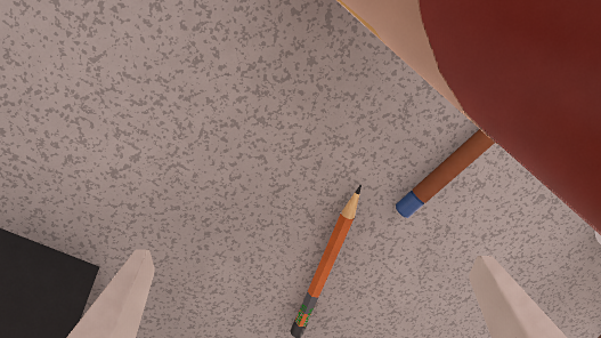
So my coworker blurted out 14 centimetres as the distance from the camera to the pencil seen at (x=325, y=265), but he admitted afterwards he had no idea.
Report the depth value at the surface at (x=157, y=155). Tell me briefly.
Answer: Roughly 16.3 centimetres from the viewpoint.
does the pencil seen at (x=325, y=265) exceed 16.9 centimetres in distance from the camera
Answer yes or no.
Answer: Yes
